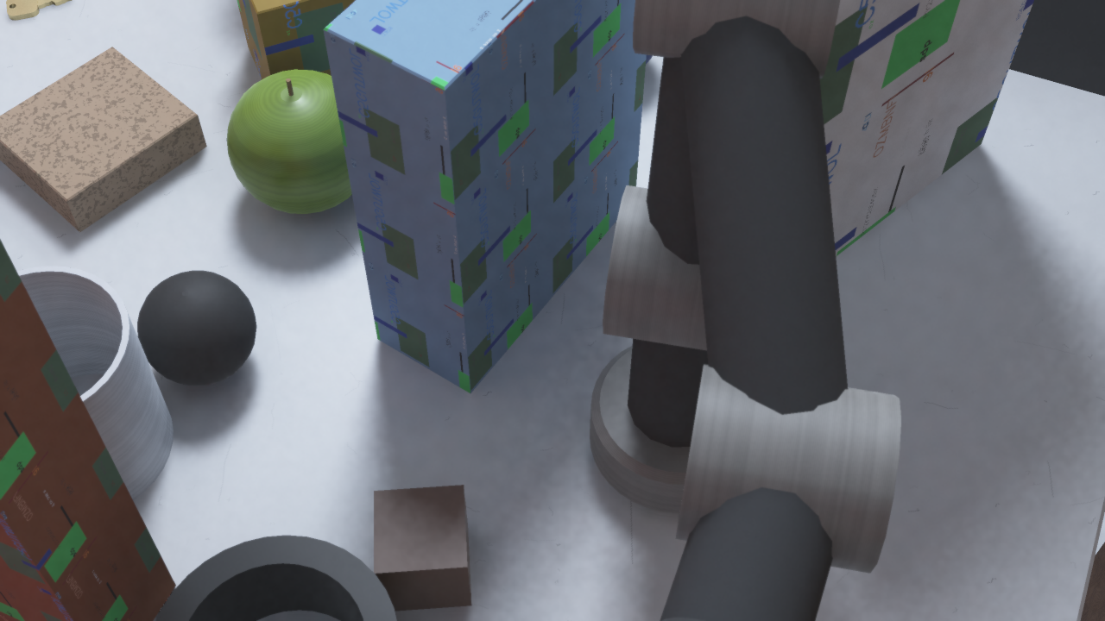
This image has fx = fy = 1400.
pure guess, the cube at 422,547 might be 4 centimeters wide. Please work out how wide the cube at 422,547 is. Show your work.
Depth: about 60.2 cm
Opposite edges: (374, 551), (468, 545)
Apparent size = sqrt((468 - 374)^2 + (551 - 545)^2) = 94 px
Real size = depth * apparent size / focal length = 60.2 * 94 / 1400 = 4.0 cm
